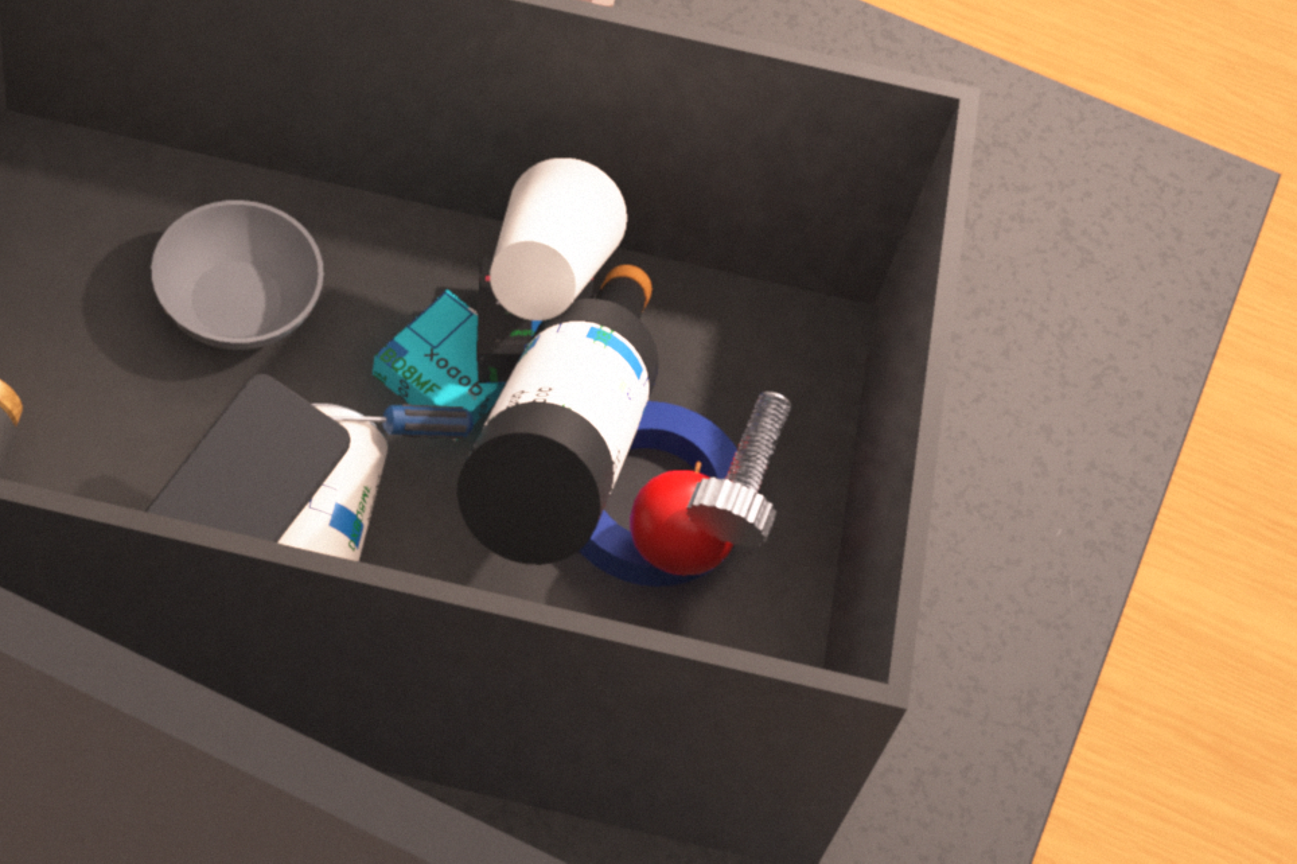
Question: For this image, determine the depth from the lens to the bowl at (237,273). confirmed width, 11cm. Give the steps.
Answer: True size = 11.0 cm (your figure)
Opposite edges: (152, 275), (322, 275)
Apparent size = 322 − 152 = 170 px
Focal length ≈ 2570 px
Distance = focal length × true size ÷ apparent size = 2570 × 11.0 ÷ 170 = 166.3 cm
